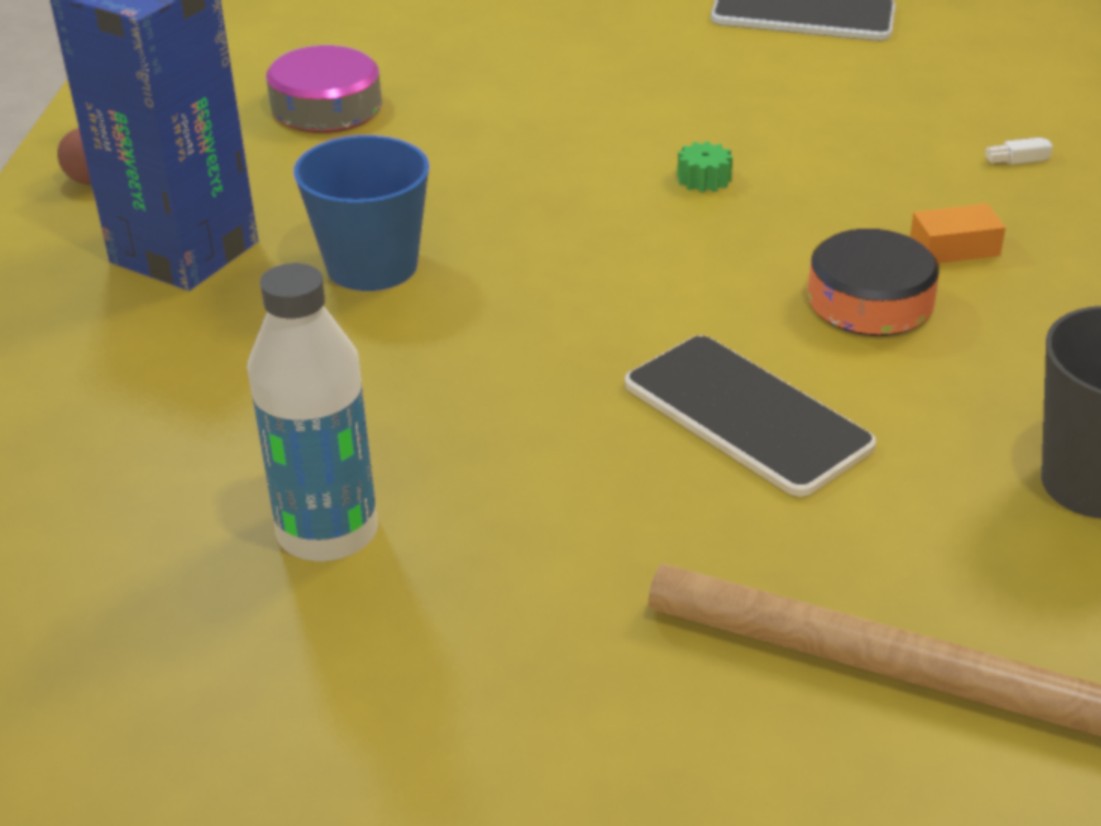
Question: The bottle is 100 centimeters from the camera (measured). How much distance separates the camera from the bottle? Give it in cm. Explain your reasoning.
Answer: Depth ≈ 100.0 cm (as stated)
So the depth is 100.0 cm.
